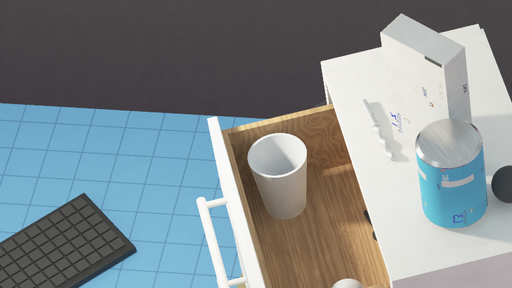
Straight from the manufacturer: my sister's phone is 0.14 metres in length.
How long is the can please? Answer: 0.13 metres
